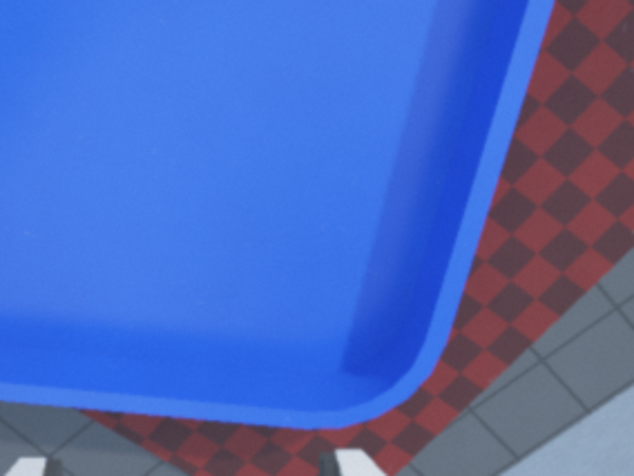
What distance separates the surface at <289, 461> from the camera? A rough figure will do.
~0.39 m
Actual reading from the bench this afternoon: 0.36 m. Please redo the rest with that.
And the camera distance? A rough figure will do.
0.36 m
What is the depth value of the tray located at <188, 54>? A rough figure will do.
~0.29 m
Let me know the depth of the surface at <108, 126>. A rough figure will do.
~0.29 m
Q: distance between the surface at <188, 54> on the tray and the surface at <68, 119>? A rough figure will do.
~0.04 m
